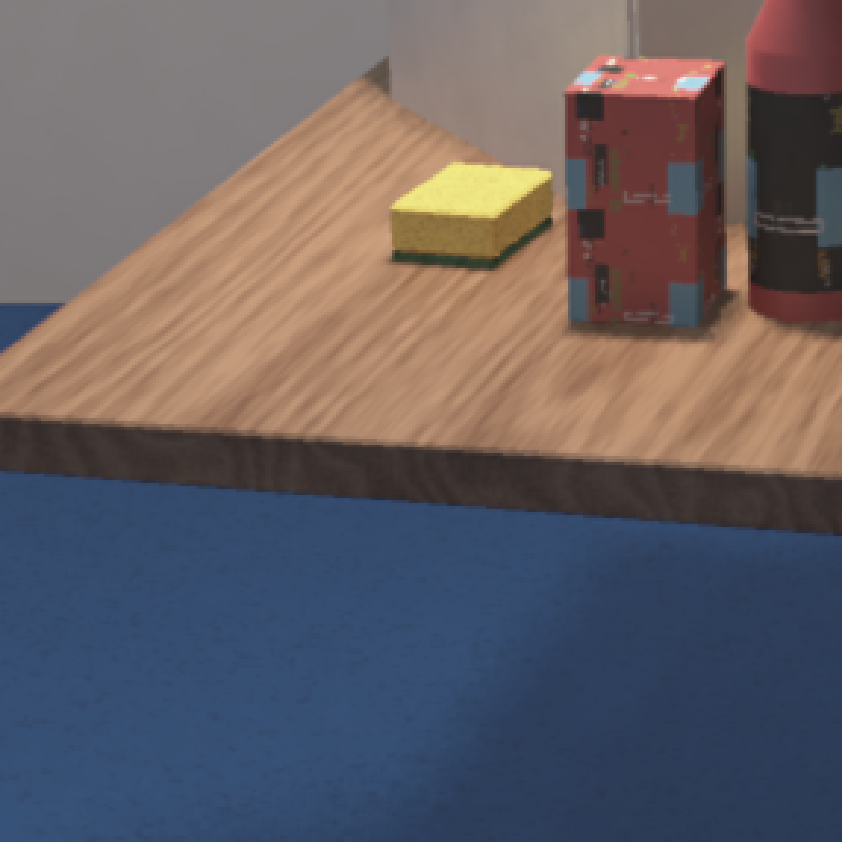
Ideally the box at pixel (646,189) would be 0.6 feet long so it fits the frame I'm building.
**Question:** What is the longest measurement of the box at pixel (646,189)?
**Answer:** 0.4 feet

